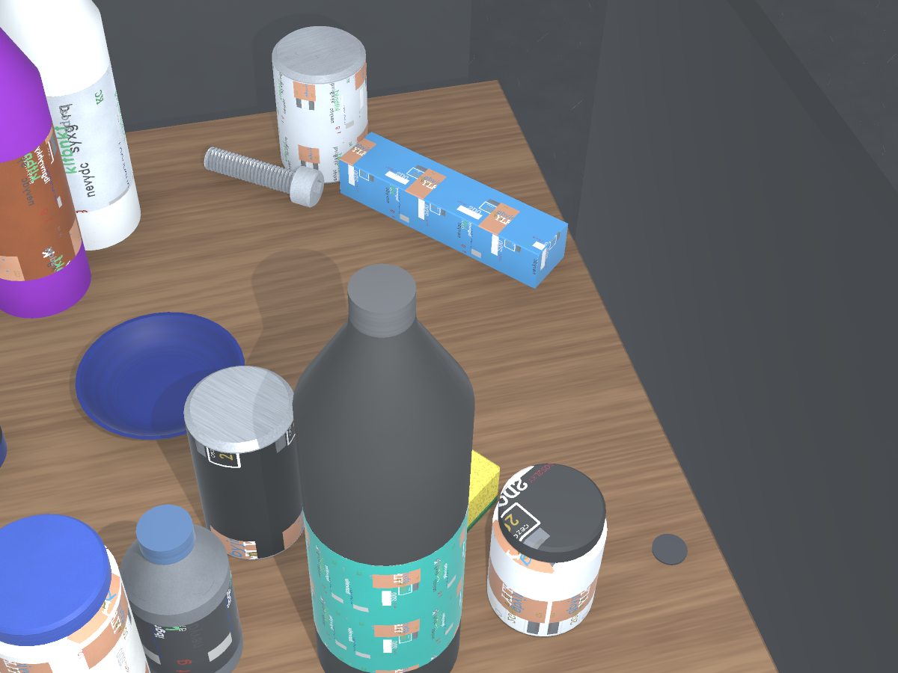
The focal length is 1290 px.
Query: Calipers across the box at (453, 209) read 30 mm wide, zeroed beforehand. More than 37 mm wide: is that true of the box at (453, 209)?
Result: No.
